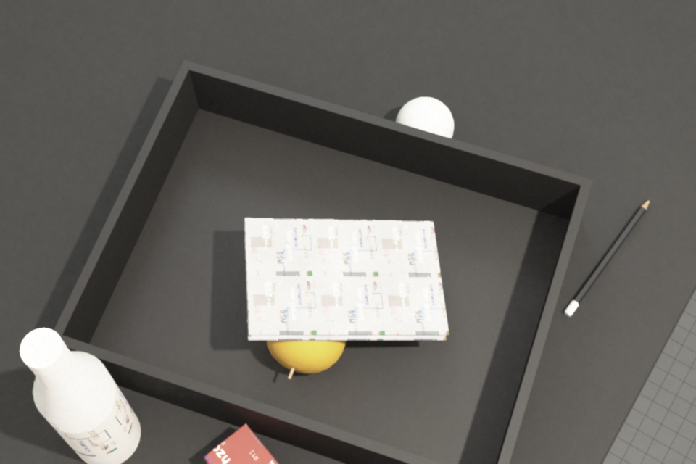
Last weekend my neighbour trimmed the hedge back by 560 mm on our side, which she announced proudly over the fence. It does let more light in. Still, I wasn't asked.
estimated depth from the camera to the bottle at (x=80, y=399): 887 mm
